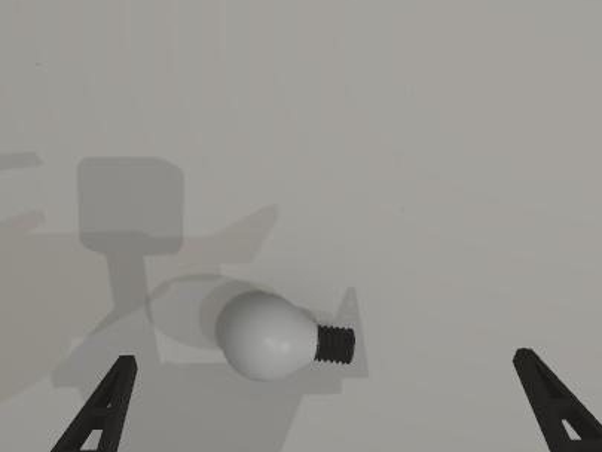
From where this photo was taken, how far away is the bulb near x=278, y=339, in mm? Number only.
220

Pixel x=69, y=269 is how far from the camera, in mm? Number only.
243

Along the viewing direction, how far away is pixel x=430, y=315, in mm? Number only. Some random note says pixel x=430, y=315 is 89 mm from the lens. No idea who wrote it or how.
263

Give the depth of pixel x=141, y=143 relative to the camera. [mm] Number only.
231

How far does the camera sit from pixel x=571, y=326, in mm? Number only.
271

